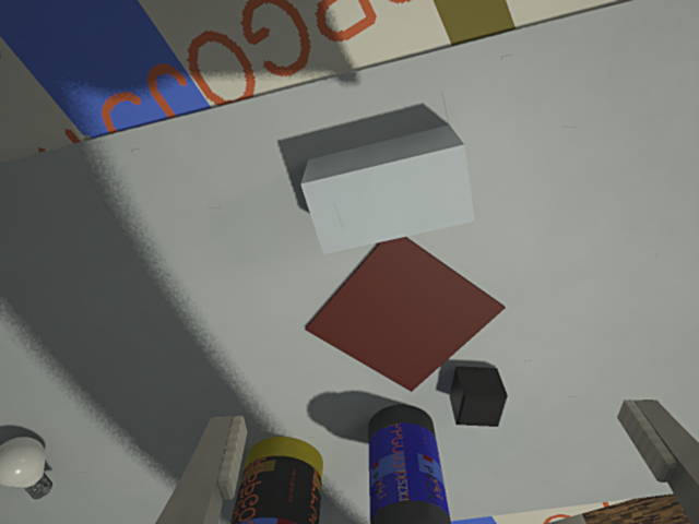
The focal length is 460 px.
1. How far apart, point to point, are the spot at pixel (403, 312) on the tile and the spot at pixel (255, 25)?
roughly 157mm
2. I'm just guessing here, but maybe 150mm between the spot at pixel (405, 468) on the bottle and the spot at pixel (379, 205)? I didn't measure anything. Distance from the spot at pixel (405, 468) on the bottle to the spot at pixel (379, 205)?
roughly 151mm
